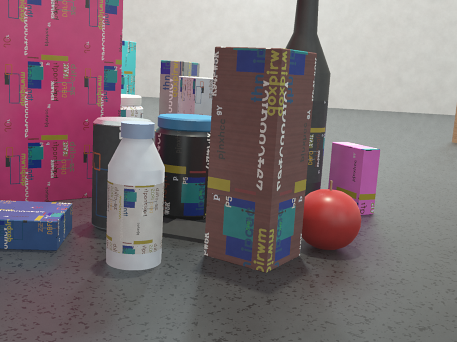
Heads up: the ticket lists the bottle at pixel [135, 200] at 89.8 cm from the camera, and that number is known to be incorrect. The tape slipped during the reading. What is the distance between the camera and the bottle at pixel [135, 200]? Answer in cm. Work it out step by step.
True size ≈ 5.0 cm
Endpoints: (107, 194), (163, 196)
Size in the image = √((163 − 107)² + (196 − 194)²) = 56 px
Focal length ≈ 560 px
Distance = focal length × true size ÷ size in the image = 560 × 5.0 ÷ 56 = 50.0 cm
